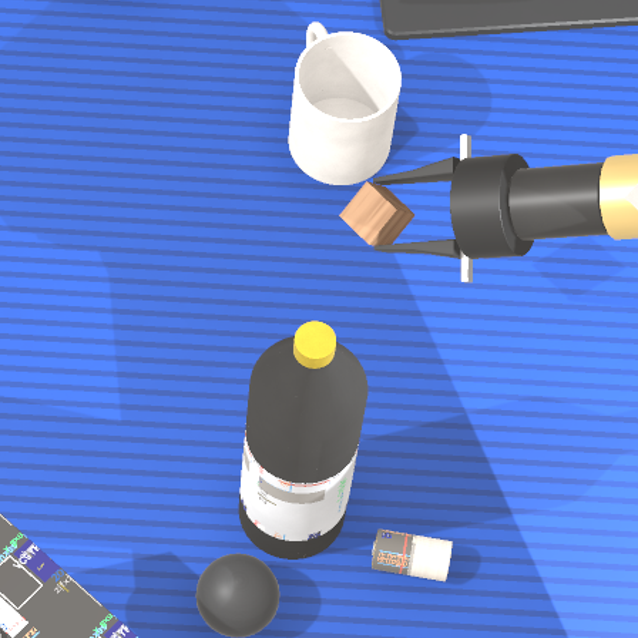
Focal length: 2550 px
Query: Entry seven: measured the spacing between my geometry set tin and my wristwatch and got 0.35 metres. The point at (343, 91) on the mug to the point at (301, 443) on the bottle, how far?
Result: About 0.49 metres, straight-line.
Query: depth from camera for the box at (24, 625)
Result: Looks like 1.82 metres.
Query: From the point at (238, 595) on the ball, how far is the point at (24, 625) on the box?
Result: approx 0.22 metres
